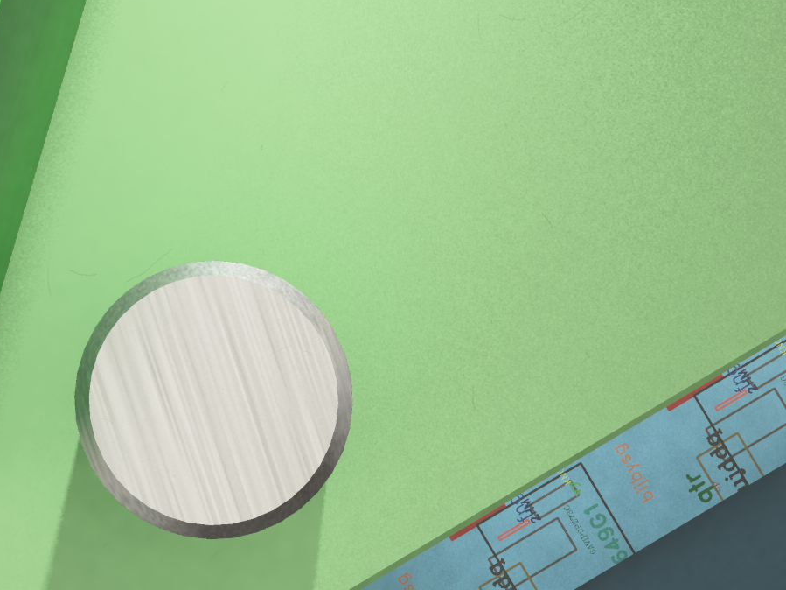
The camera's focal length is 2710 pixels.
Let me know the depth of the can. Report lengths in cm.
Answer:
Depth: 71.8 cm.
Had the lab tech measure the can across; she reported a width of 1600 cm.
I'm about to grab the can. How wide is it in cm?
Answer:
About 7.4 cm, going by the photo. Is 1600 cm a typo?
